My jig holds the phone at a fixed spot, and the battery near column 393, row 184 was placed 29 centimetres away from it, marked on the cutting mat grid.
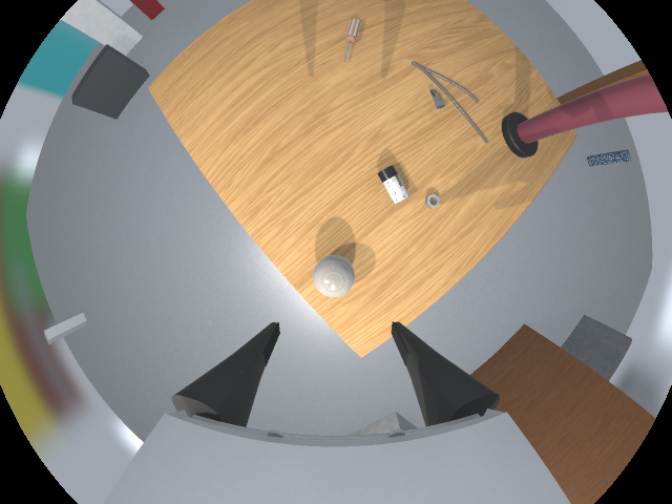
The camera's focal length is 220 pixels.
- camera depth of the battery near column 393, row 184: 29 centimetres.
